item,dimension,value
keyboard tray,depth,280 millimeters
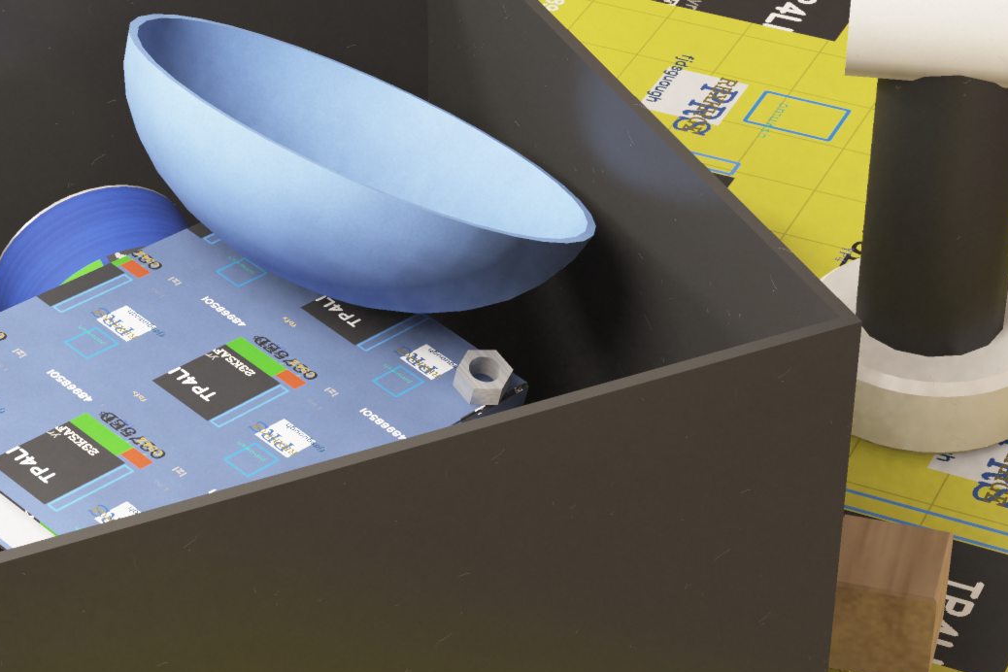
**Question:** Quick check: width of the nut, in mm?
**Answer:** roughly 17 millimeters

